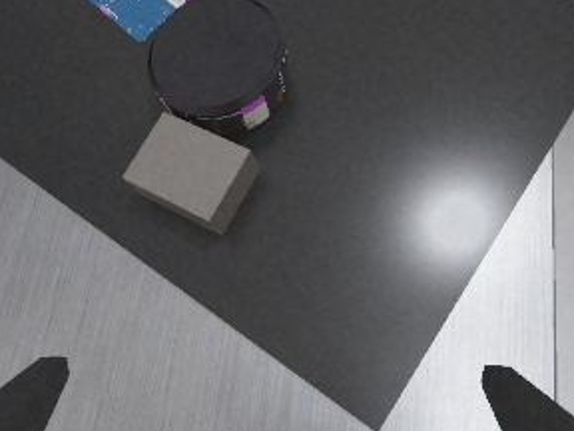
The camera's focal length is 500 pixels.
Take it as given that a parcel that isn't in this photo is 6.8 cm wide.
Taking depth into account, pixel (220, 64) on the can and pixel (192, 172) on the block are 6.7 cm apart.
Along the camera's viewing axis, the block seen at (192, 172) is 27.6 cm out.
